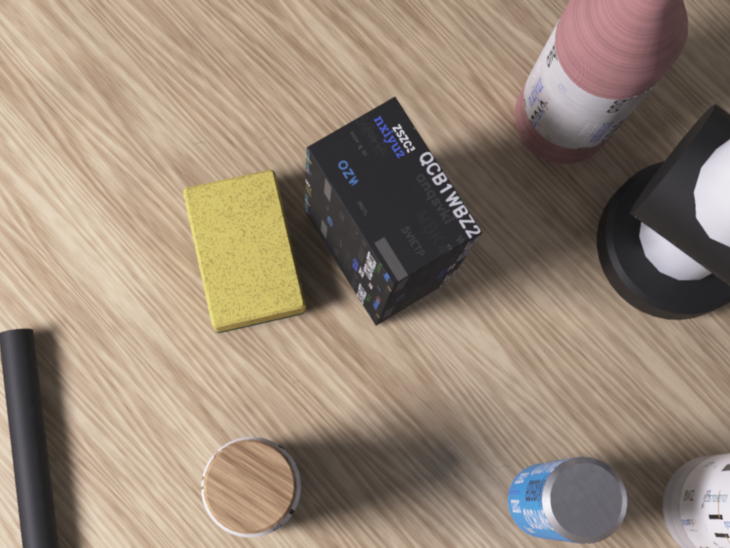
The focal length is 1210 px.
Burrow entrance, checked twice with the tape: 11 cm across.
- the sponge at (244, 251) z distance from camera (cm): 86.7
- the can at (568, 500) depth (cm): 74.5
